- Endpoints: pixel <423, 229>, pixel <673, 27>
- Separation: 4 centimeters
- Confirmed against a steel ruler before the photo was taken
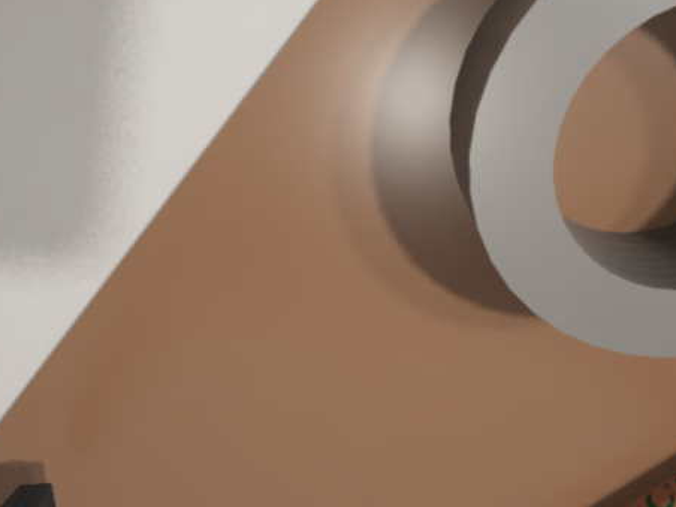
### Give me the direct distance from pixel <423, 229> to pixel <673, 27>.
4 centimeters.

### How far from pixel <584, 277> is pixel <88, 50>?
6.9 centimeters.

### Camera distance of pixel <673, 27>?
9.2 centimeters.

